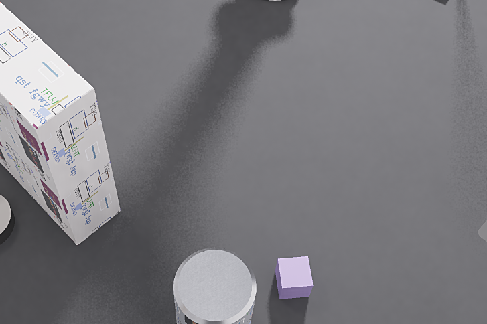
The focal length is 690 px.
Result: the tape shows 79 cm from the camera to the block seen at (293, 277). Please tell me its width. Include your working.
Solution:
Distance from the camera ≈ 79.0 cm (from the question)
Endpoints: (276, 279), (310, 276)
Size in the image = sqrt((310 - 276)^2 + (279 - 276)^2) = 34 px
Real size = distance from the camera * size in the image / focal length = 79.0 * 34 / 690 = 3.9 cm
